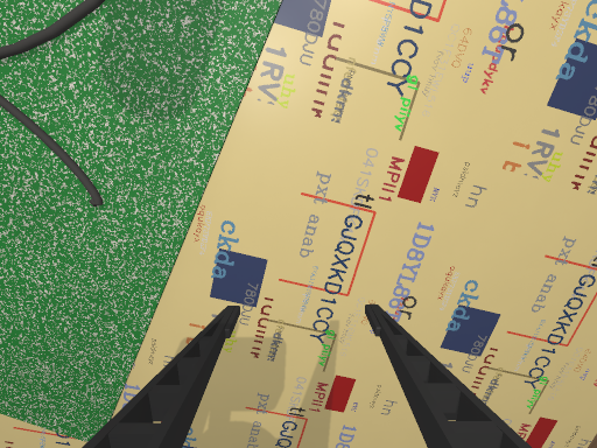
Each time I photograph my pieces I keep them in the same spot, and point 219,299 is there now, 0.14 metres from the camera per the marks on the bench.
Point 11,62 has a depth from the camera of 0.111 metres.
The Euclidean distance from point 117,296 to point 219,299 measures 0.054 metres.
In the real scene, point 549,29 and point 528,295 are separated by 0.13 metres, point to point.
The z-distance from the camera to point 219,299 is 0.14 metres.
